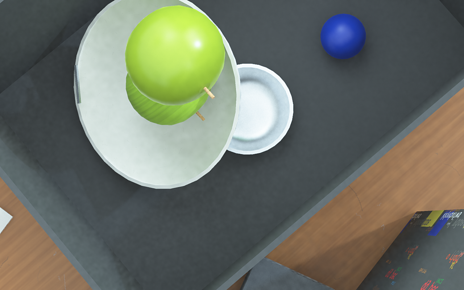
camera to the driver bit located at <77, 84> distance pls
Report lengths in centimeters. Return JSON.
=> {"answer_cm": 71.3}
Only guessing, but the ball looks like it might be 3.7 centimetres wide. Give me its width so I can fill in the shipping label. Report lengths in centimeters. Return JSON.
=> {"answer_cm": 3.9}
